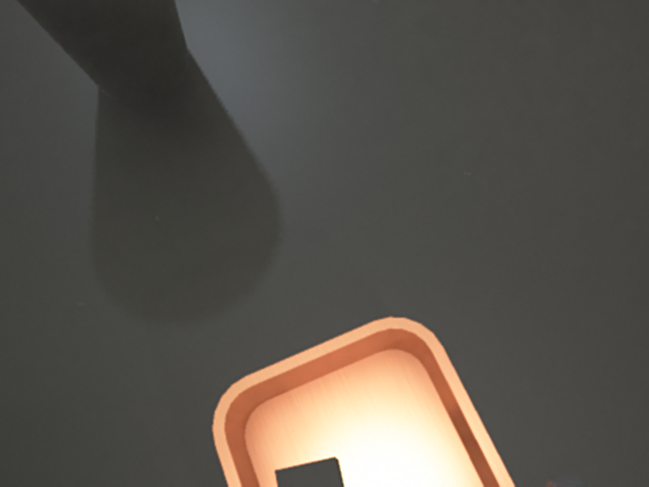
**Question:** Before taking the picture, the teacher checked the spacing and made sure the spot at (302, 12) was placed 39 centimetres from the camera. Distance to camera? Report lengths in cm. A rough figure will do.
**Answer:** 39 centimetres

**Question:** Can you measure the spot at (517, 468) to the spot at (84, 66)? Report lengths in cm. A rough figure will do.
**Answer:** 31 centimetres

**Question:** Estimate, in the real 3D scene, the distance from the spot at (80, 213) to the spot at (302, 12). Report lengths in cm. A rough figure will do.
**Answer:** 19 centimetres

